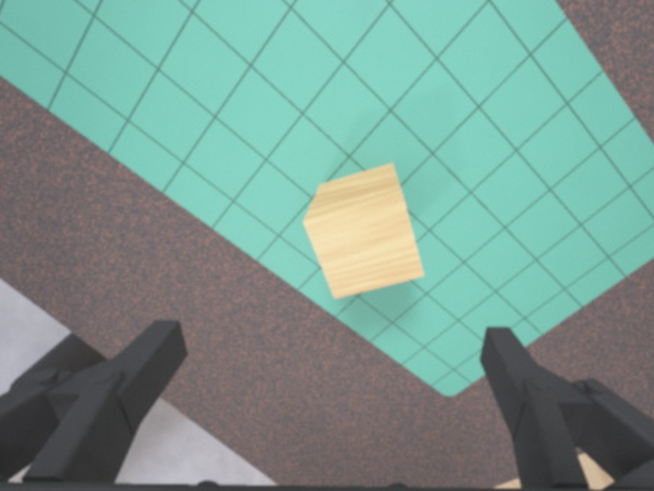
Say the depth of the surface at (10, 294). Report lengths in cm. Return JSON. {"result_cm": 53.8}
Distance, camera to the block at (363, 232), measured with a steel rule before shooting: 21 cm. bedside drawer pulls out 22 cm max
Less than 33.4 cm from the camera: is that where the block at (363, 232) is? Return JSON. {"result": true}
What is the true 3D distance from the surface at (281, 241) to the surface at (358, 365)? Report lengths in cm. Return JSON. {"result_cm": 16.4}
